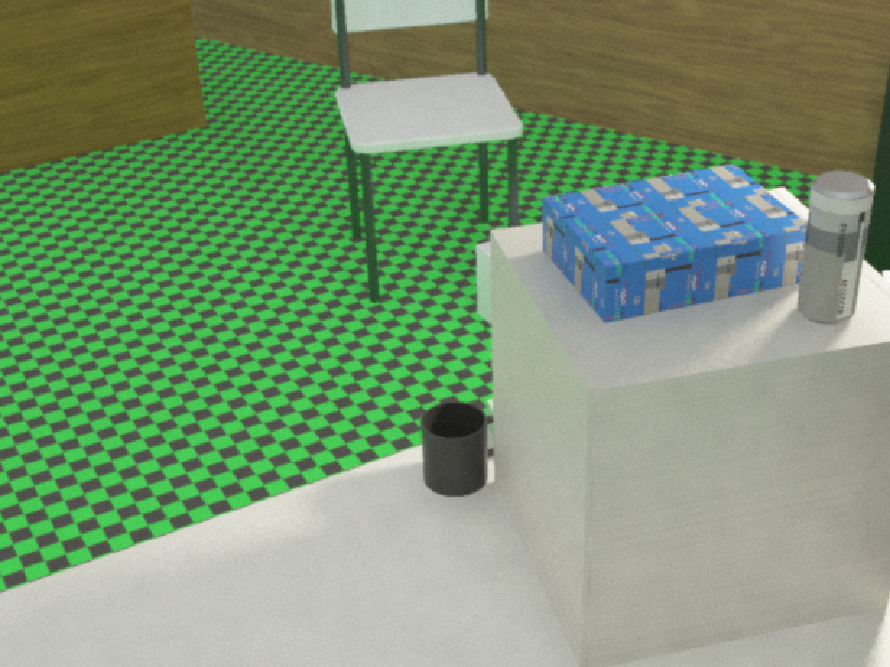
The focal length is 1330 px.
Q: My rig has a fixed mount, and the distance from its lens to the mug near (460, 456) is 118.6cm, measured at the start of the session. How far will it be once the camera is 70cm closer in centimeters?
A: 48.6cm.
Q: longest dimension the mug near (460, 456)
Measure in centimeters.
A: 8.7cm.
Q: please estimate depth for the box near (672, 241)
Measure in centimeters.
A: 96.5cm.
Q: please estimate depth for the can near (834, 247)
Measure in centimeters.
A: 91.5cm.
